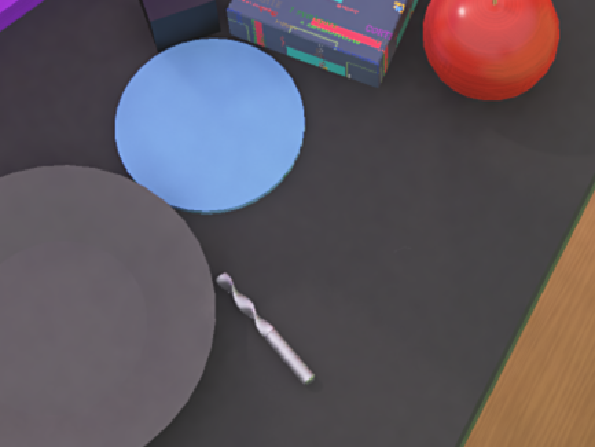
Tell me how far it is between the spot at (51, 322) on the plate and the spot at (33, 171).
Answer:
7.6 cm
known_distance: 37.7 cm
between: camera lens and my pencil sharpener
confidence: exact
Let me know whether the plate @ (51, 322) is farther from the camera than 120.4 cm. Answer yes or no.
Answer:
no
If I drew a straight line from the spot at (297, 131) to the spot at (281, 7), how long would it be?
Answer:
6.4 cm
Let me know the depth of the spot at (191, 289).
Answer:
84.4 cm
